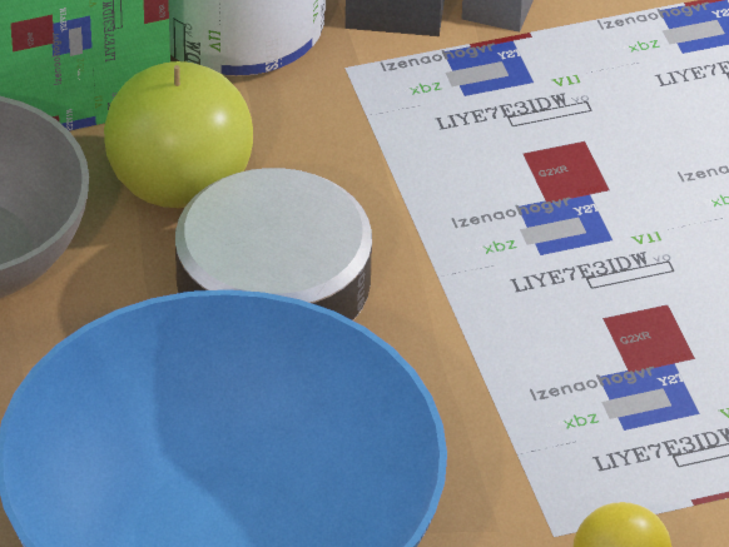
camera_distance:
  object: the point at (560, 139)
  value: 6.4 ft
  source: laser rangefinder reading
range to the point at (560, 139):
6.4 ft
